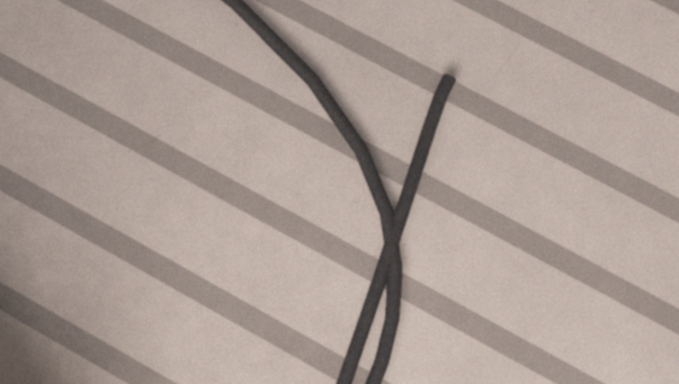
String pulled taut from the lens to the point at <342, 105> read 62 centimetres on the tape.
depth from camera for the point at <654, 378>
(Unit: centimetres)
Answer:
59
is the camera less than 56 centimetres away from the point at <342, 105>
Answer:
No.
